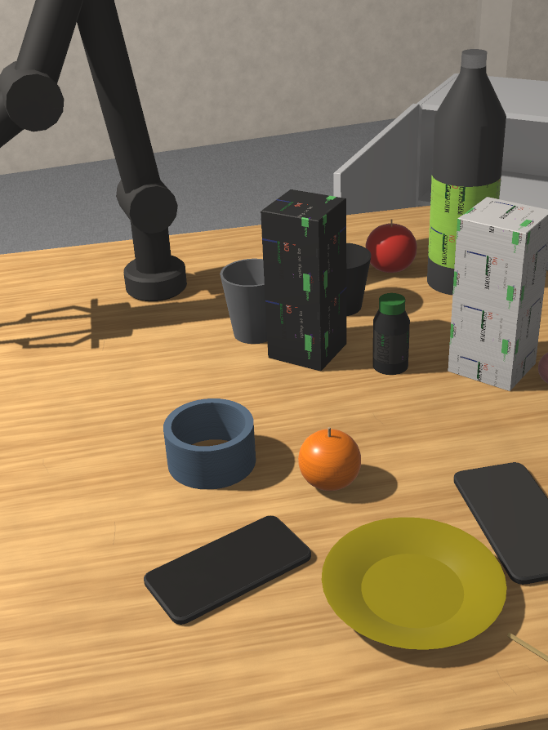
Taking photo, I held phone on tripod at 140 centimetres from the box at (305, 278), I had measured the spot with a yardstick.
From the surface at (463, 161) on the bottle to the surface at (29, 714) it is 105 centimetres.
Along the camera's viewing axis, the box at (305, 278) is 140 centimetres out.
